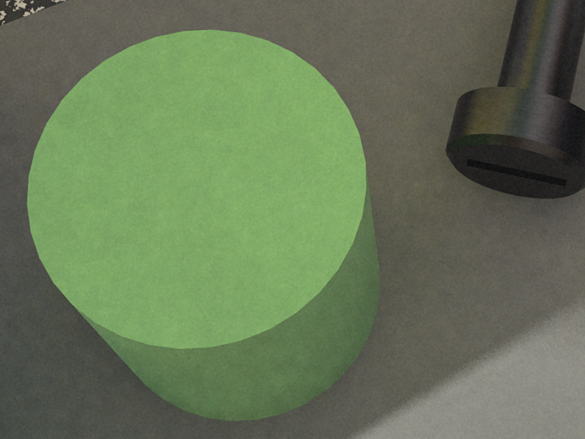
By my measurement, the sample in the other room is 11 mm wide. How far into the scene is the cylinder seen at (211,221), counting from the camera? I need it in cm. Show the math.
Real size: about 5.6 cm
Edge pixels: (97, 331), (345, 106)
Size in the image = sqrt((345 - 97)^2 + (331 - 106)^2) = 335 px
Focal length: about 1410 px
Depth = focal length * real size / size in the image = 1410 * 5.6 / 335 = 23.6 cm
